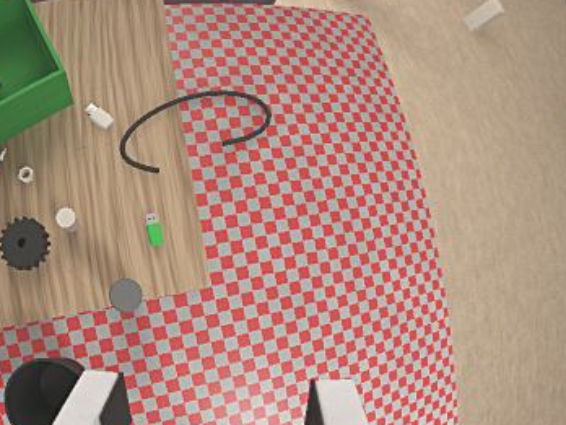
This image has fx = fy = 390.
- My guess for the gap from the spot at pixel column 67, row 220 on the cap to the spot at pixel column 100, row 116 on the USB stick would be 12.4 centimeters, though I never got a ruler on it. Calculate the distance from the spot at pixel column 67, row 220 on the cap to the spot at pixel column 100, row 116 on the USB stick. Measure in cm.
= 13.3
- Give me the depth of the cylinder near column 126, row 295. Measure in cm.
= 30.8
